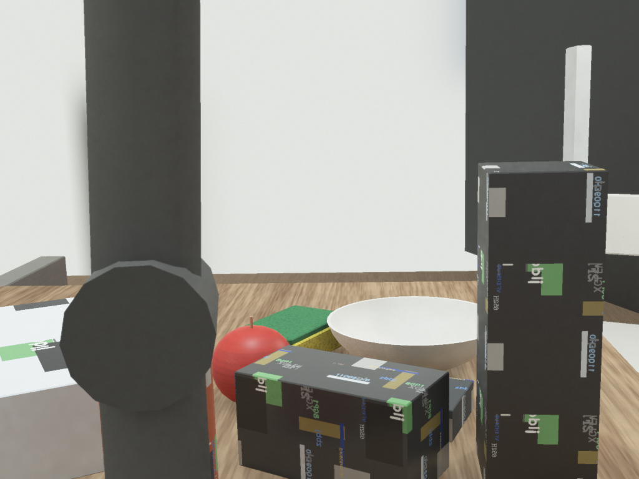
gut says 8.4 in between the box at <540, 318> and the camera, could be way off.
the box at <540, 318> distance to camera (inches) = 18.7
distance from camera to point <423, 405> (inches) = 19.5
